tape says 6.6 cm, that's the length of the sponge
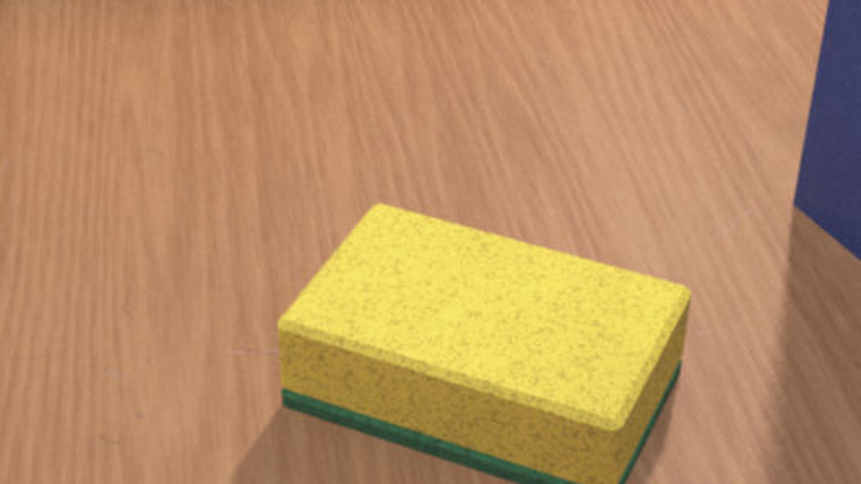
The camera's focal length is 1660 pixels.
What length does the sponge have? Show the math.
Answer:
Physical size: about 6.6 cm (given)
Answer: 6.6 cm
